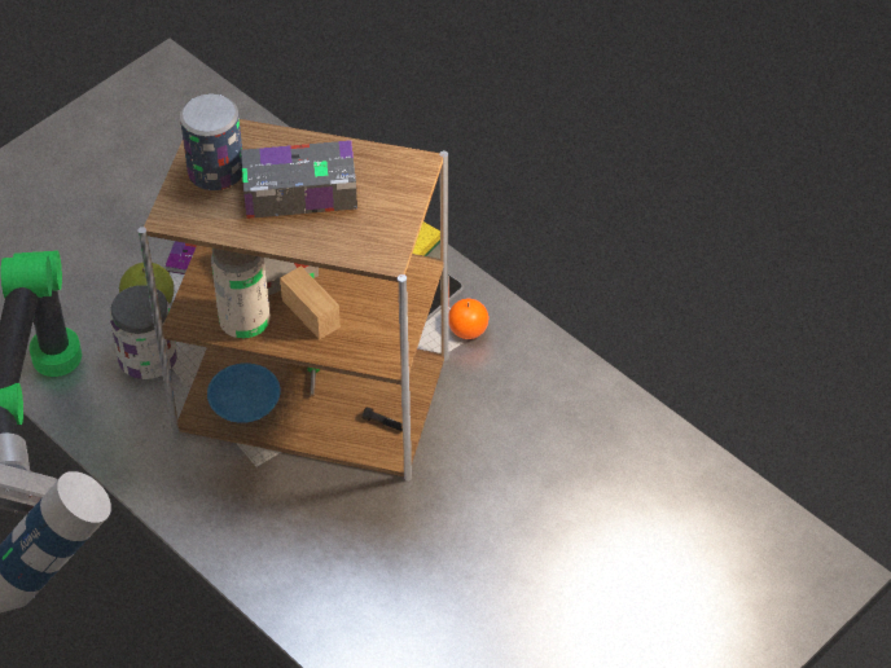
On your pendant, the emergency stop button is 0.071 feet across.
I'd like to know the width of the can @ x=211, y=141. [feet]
0.2 feet
